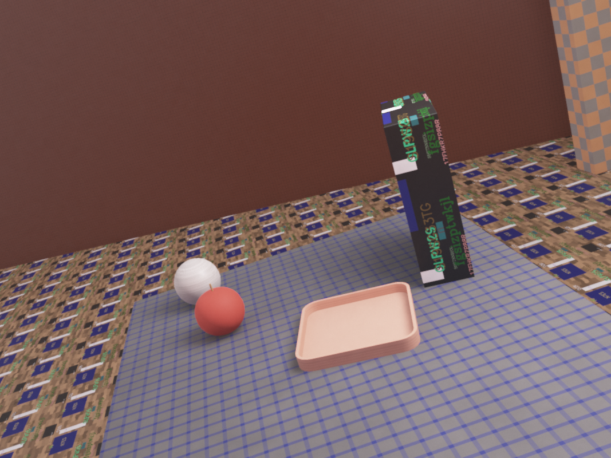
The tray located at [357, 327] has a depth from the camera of 75.5 centimetres.
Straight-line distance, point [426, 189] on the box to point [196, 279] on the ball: 34.9 centimetres.
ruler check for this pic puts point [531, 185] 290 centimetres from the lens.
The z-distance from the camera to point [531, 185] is 290 centimetres.
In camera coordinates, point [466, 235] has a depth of 92.2 centimetres.
